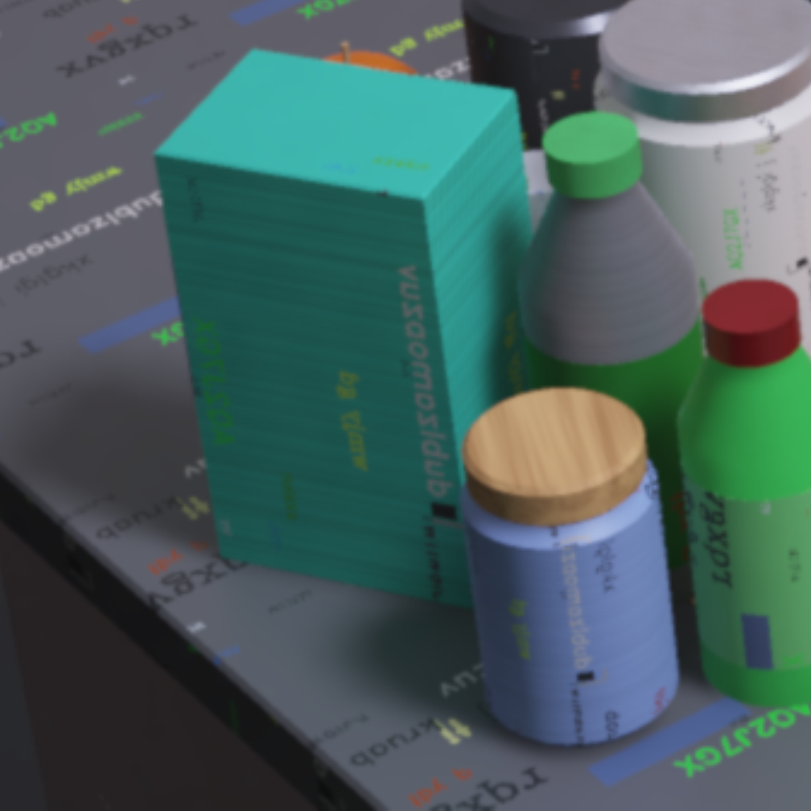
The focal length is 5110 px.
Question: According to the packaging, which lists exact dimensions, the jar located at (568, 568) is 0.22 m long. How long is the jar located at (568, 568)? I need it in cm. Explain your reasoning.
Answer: Actual size: about 22.0 cm (as stated)
So the length is 22.0 cm.
